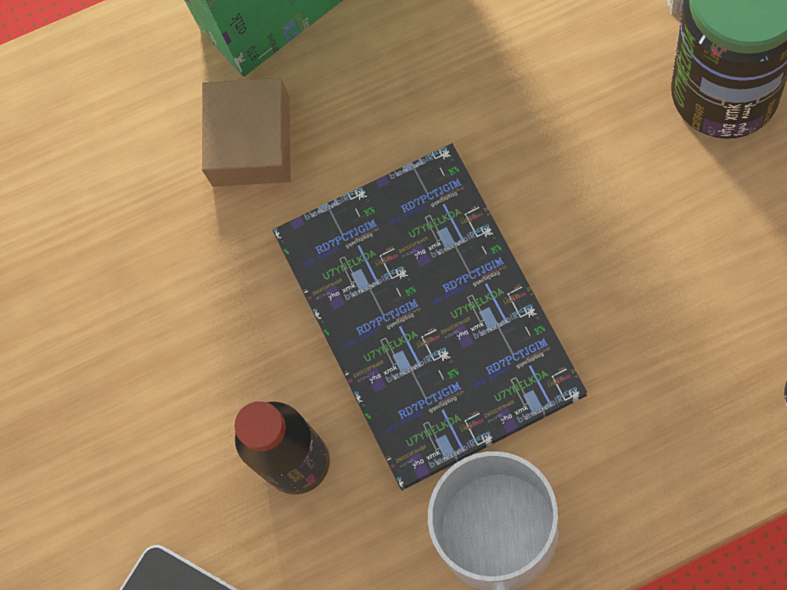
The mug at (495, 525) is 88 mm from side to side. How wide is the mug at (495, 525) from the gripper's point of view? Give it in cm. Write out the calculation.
Physical size ≈ 8.8 cm (as stated)
Answer: 8.8 cm
